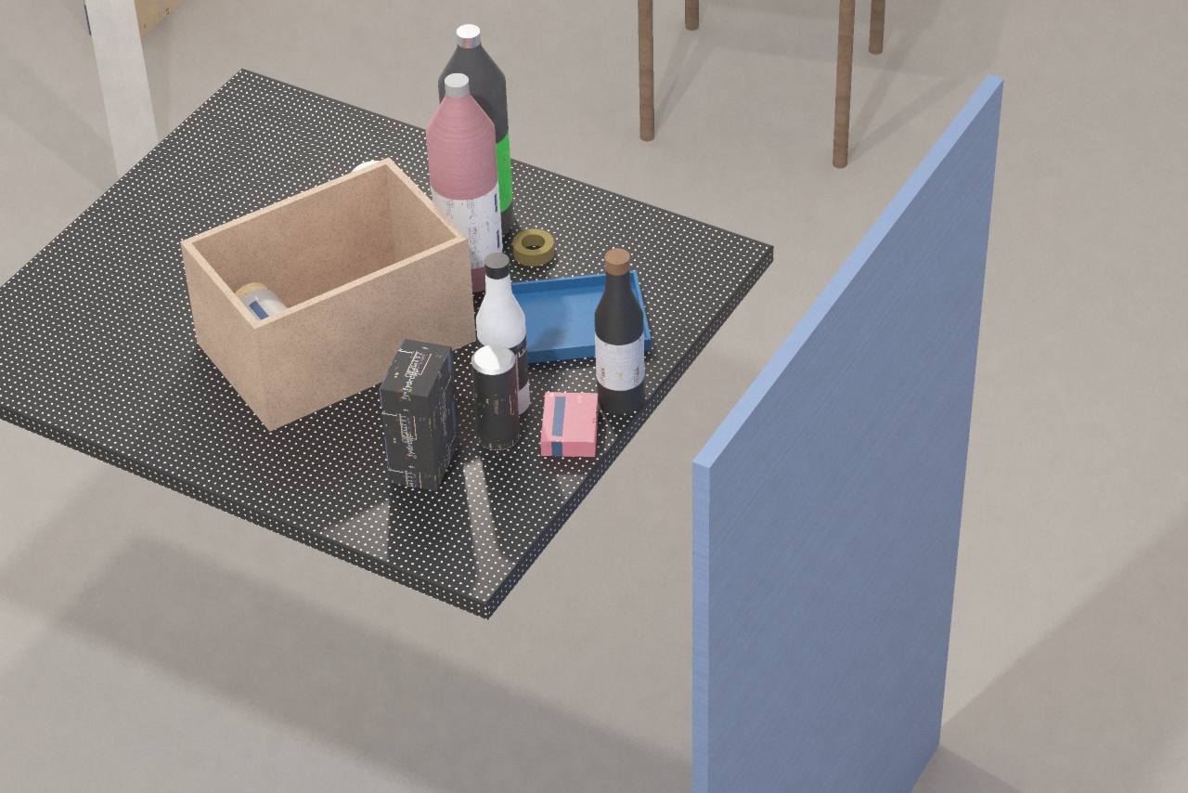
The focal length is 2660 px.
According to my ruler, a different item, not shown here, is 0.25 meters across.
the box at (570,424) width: 0.07 meters
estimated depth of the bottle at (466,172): 3.36 meters
